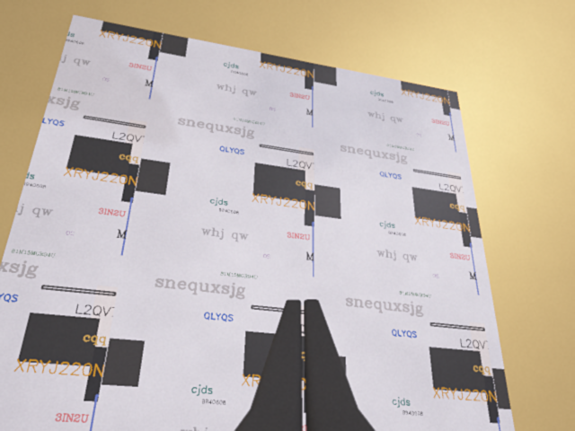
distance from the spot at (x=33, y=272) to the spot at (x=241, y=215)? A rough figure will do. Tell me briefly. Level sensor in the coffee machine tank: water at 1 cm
Roughly 9 cm in a straight line.
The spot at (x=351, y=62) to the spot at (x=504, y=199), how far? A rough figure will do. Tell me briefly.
It comes to 11 cm.
